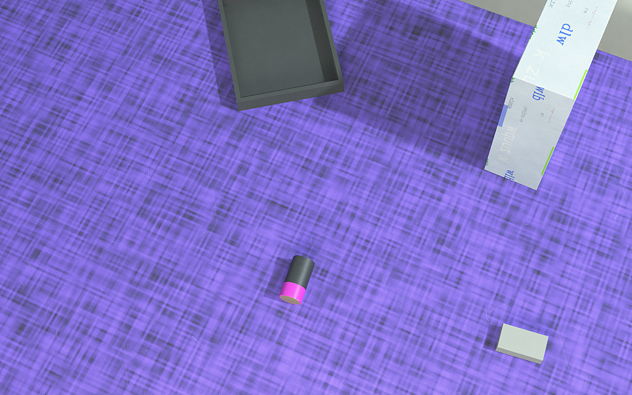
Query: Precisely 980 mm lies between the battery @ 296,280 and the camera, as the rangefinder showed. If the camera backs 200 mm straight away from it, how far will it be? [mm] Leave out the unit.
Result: 1180
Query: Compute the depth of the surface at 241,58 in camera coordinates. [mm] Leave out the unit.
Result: 1111
